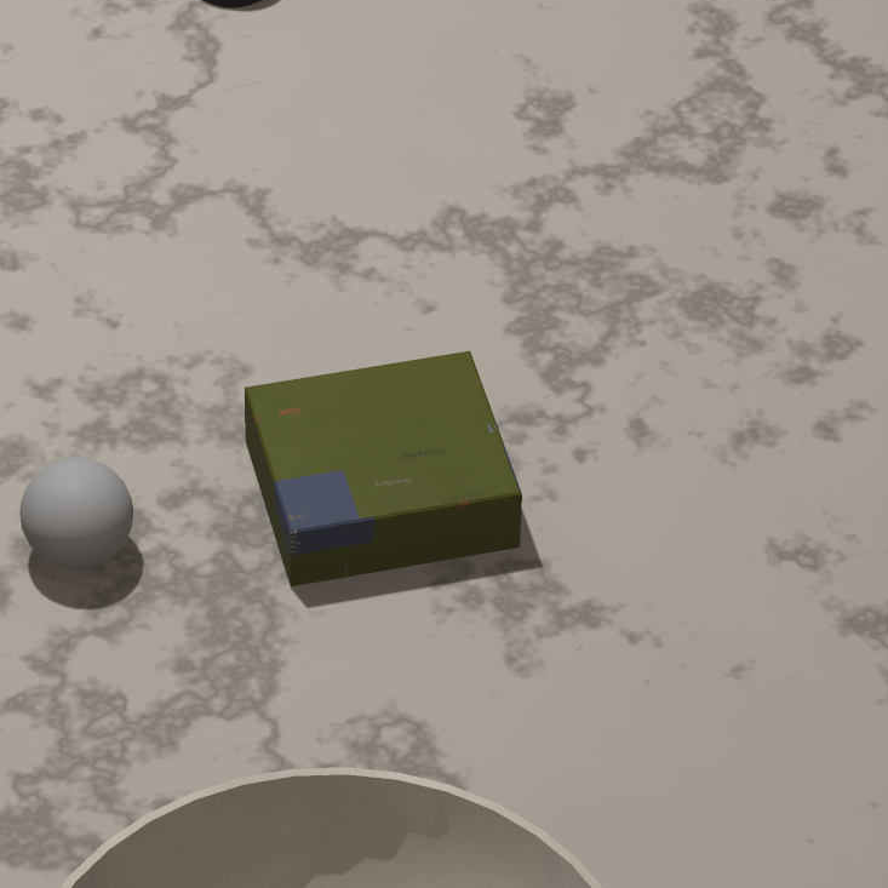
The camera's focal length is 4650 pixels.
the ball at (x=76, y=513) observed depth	1.57m
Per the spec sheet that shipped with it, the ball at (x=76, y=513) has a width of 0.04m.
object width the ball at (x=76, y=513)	0.04m
